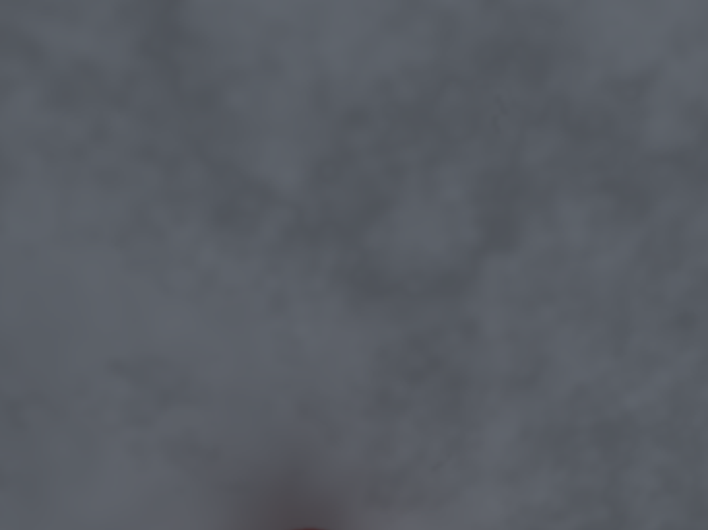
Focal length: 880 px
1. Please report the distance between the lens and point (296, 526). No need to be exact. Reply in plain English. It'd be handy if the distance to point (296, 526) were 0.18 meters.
Relative to the camera, point (296, 526) sits at a depth of 0.15 meters.
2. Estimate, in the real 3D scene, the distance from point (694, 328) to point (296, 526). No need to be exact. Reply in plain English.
The vector from point (694, 328) to point (296, 526) has a length of 0.07 meters.
